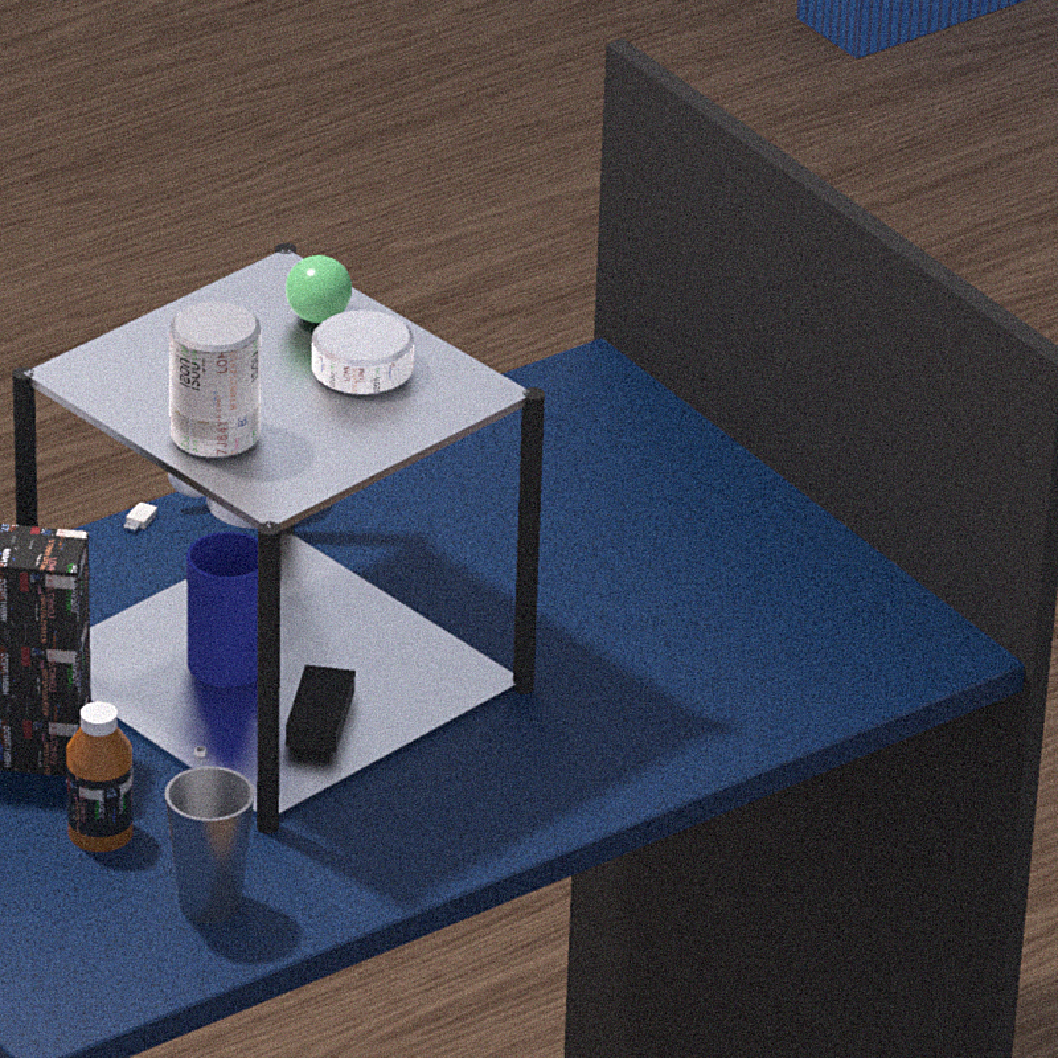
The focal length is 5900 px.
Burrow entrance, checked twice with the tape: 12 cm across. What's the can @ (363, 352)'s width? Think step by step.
Depth ≈ 489.7 cm
Edges: (312, 353), (413, 353)
Span in pixels = 413 - 312 = 101 px
Actual span = depth · span in pixels / focal length = 489.7 · 101 / 5900 = 8.4 cm
